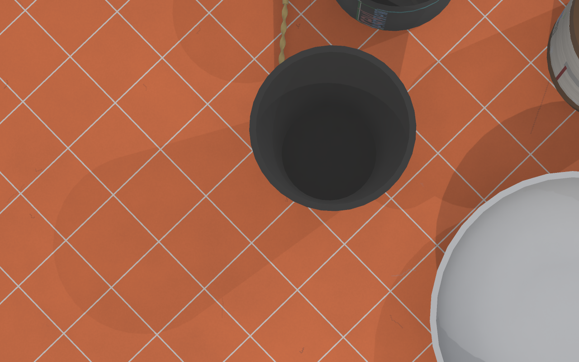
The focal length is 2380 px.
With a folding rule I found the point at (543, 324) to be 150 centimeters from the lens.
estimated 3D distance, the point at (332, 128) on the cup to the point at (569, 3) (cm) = 17.8
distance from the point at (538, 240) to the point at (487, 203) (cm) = 5.7
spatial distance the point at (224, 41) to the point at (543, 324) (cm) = 27.1
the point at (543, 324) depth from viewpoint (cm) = 150
